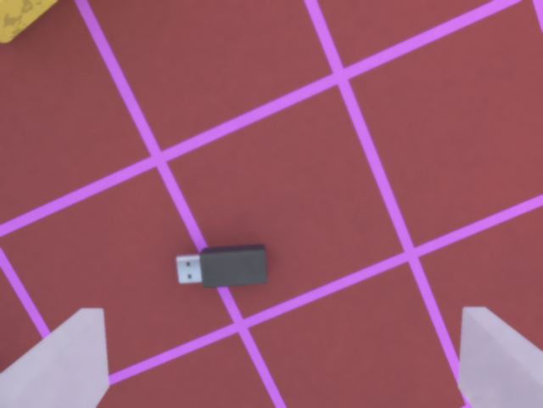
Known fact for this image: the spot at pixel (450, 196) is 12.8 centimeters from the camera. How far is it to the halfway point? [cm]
6.4
